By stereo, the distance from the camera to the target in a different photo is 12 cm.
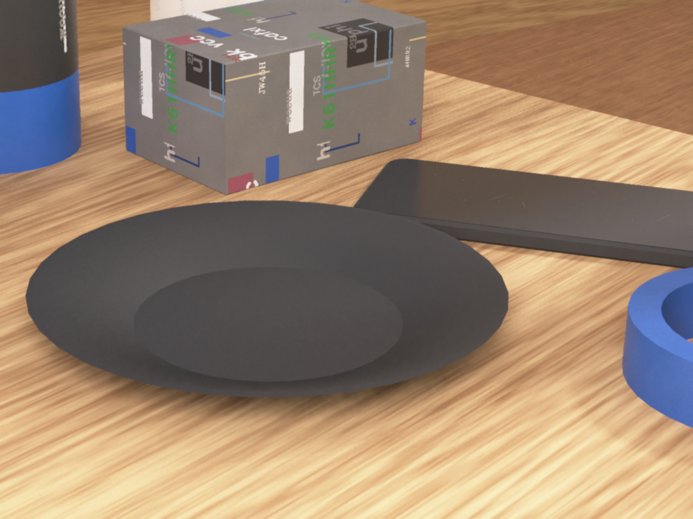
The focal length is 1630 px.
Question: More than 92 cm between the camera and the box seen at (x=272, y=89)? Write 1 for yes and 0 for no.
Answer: 0

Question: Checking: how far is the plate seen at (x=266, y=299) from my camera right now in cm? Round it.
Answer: 64 cm

